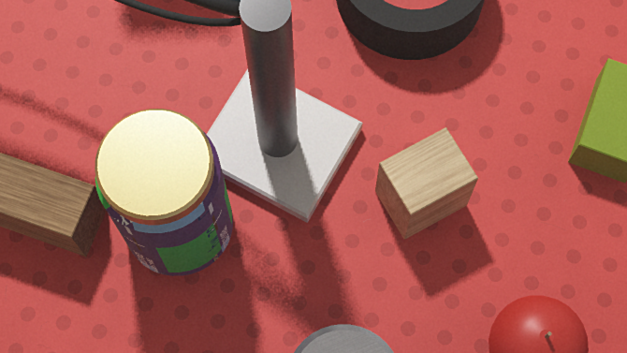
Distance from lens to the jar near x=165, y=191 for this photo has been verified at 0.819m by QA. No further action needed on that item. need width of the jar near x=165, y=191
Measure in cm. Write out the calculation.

Depth = 81.9 cm, as given
Endpoints: (114, 222), (218, 160)
Apparent size = √((218 - 114)² + (222 - 160)²) = 121 px
Focal length ≈ 1150 px
True size = depth × apparent size / focal length = 81.9 × 121 / 1150 = 8.6 cm
